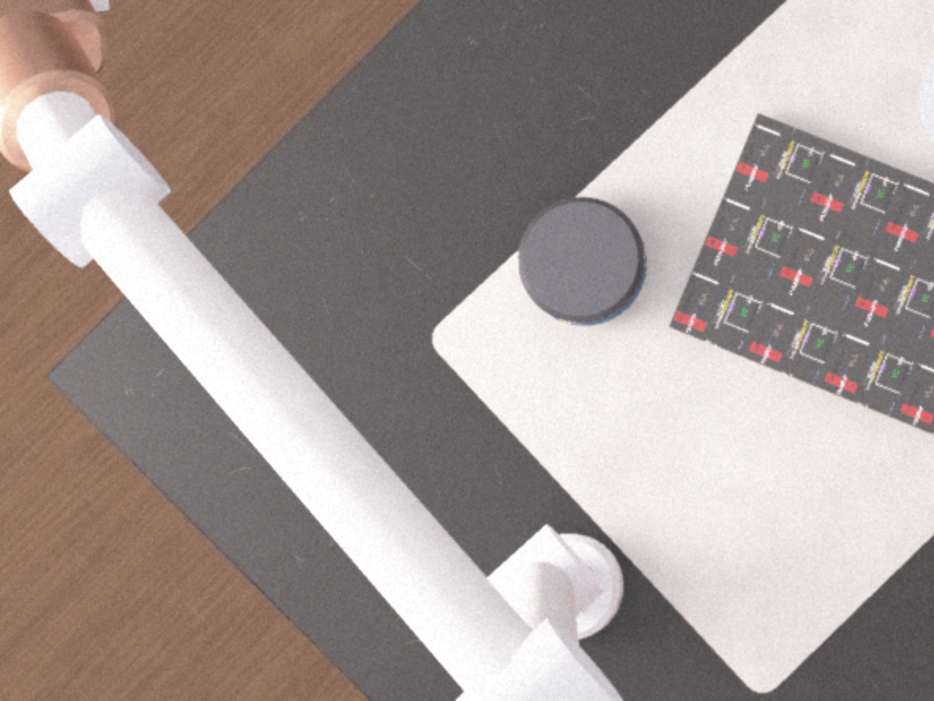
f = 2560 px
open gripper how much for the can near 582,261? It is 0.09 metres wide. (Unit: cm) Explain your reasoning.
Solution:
True size = 9.0 cm (from the question)
So the width is 9.0 cm.
